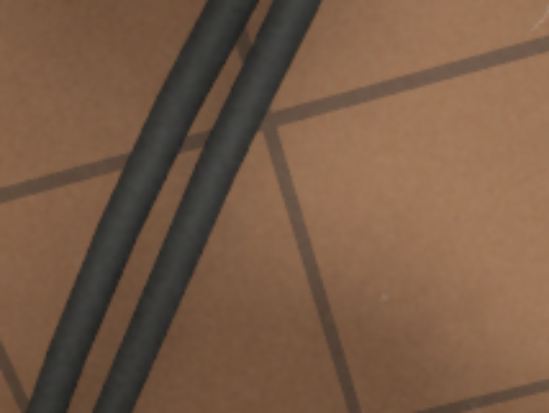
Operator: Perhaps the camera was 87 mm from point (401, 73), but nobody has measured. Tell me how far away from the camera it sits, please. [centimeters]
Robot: 10.8cm
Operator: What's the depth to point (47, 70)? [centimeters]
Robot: 11.4cm
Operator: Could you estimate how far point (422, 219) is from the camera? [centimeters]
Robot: 11.1cm
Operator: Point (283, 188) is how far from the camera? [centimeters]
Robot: 11.3cm
